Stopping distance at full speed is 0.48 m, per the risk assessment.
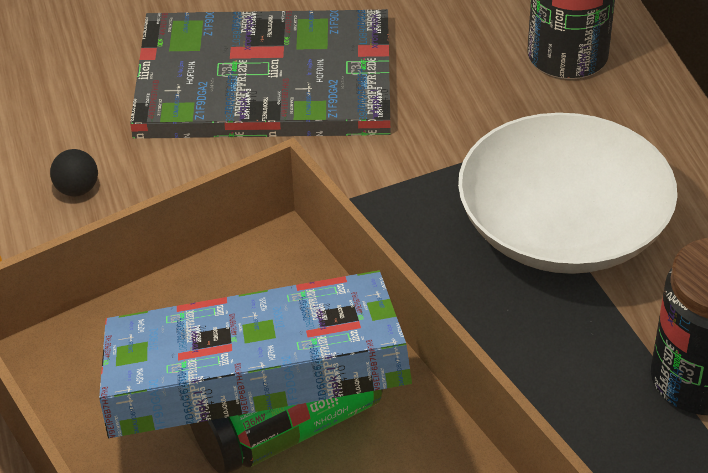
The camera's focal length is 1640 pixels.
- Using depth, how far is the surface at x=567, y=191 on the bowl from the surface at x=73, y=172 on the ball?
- 0.412 m
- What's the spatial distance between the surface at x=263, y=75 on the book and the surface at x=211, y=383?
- 0.468 m
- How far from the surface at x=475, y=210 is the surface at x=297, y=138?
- 0.192 m
